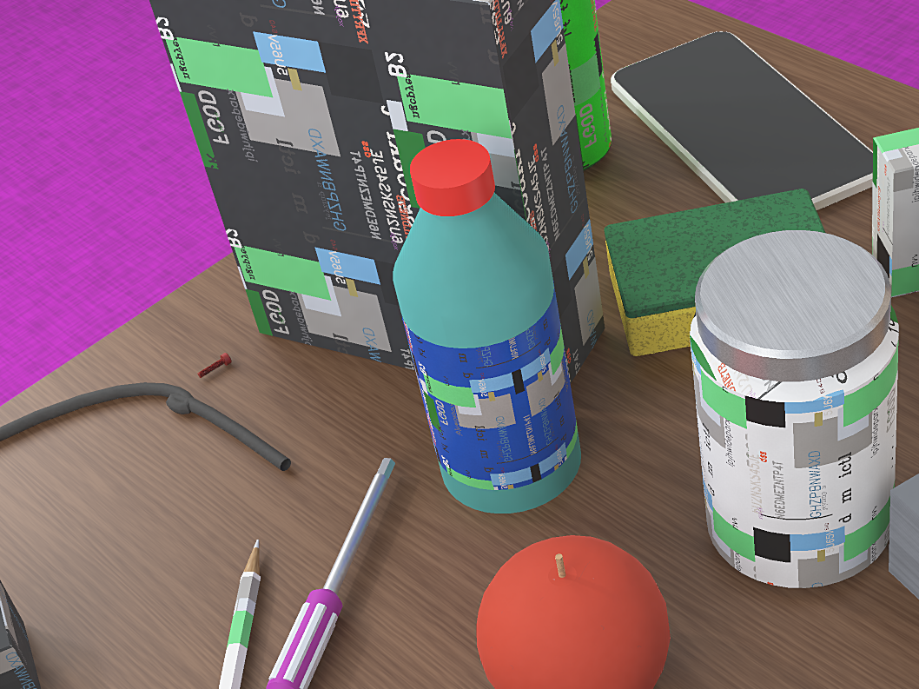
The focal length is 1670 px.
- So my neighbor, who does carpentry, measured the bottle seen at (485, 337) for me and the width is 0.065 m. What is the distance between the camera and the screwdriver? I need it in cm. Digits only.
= 71.7
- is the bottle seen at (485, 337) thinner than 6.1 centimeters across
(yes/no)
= no
